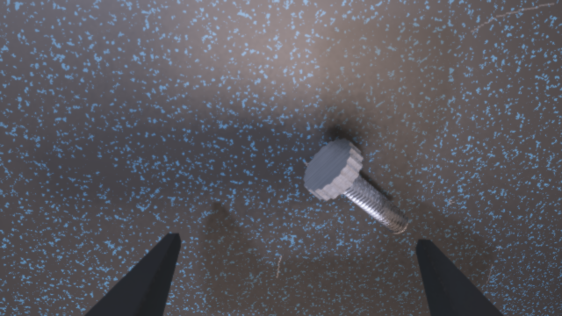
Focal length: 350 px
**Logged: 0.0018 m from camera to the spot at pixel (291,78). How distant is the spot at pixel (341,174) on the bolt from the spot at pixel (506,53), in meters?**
I'd say 0.079 m.

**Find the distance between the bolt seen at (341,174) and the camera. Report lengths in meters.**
It's 0.121 m away.

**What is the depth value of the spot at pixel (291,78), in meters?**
It looks closer to 0.128 m, so I'd double-check that 0.0018 m.

